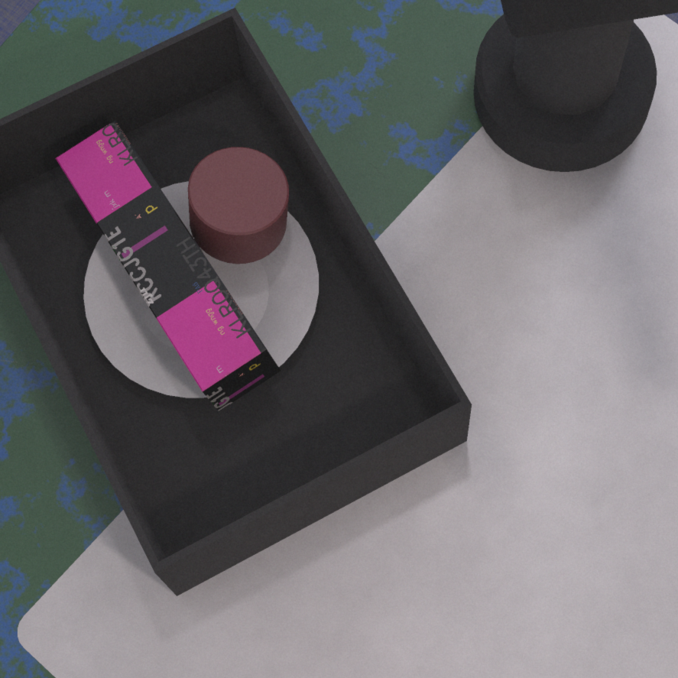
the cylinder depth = 83 cm
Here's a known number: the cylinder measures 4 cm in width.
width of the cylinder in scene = 4 cm
